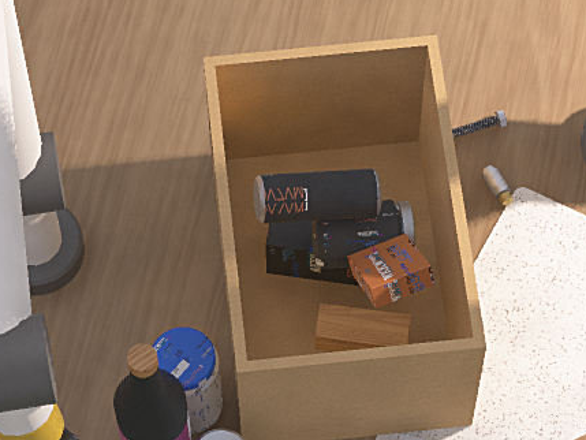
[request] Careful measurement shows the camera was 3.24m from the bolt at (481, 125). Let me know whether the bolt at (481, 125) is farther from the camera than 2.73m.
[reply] yes
